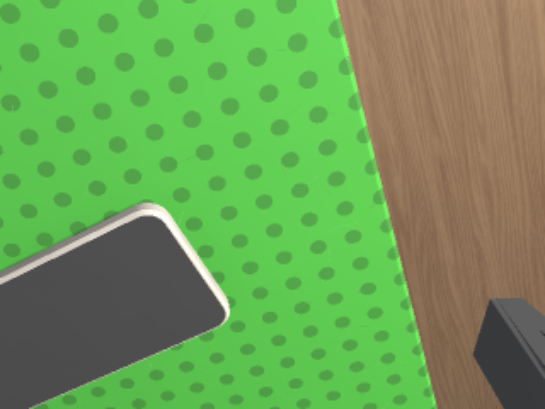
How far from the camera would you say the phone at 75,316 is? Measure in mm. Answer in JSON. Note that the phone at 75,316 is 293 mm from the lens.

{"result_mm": 293}

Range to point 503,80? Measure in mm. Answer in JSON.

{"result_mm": 976}

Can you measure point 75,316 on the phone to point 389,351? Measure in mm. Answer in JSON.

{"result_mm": 157}

